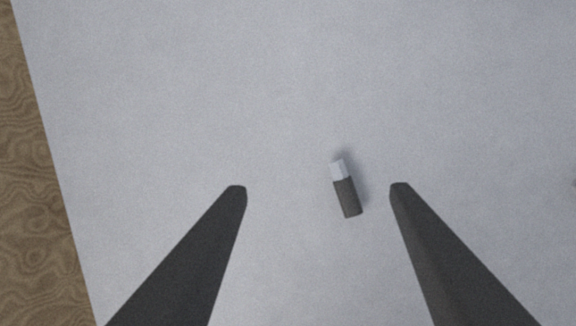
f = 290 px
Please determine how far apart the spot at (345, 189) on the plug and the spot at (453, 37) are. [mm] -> 141 mm
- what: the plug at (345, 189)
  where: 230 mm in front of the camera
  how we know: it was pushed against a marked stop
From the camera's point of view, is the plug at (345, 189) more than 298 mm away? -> no
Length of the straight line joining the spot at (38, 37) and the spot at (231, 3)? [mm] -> 210 mm
